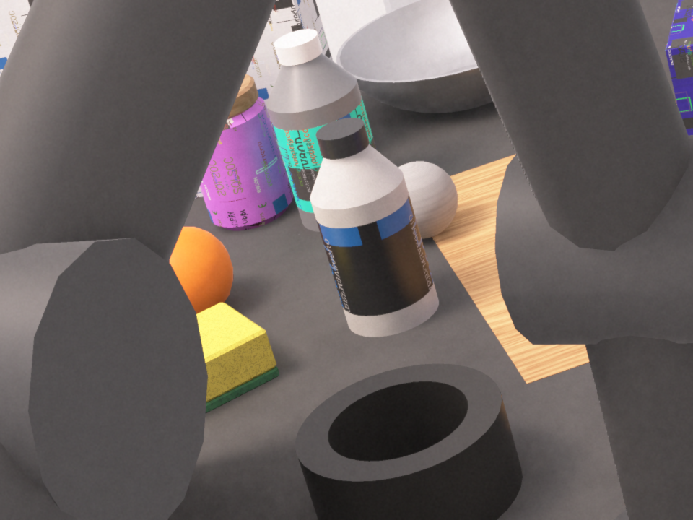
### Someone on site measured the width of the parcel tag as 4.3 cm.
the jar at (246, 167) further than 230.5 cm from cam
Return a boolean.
False

